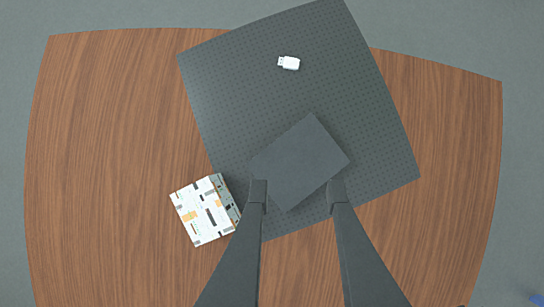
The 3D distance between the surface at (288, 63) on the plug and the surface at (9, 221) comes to 2.432 meters.
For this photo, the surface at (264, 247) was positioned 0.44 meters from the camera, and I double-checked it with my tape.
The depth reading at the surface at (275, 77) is 0.439 meters.
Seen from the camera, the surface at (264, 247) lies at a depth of 0.44 meters.
